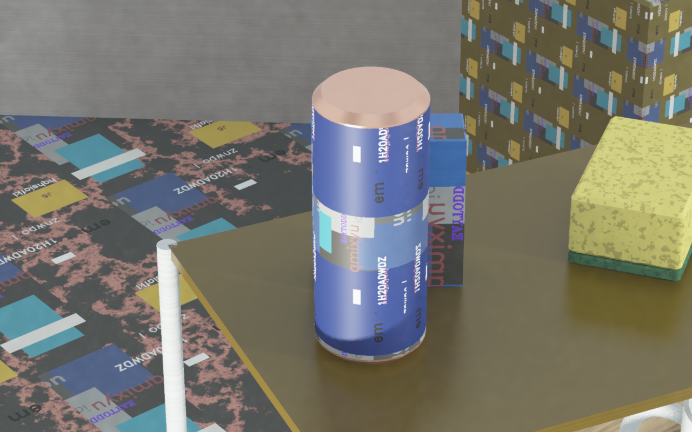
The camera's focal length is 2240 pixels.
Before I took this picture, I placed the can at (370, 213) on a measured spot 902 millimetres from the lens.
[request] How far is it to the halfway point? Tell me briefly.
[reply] It works out to 451 millimetres.
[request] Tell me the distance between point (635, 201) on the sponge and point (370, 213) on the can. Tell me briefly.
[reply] It comes to 147 millimetres.
